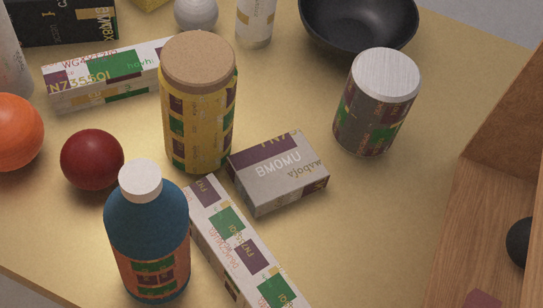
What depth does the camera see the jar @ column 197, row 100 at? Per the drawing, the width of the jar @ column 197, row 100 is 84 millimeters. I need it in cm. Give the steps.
True size: about 8.4 cm (from the question)
Edges: (161, 102), (234, 102)
Apparent size = 234 - 161 = 73 px
Focal length: about 560 px
Depth = focal length * true size / apparent size = 560 * 8.4 / 73 = 64.4 cm
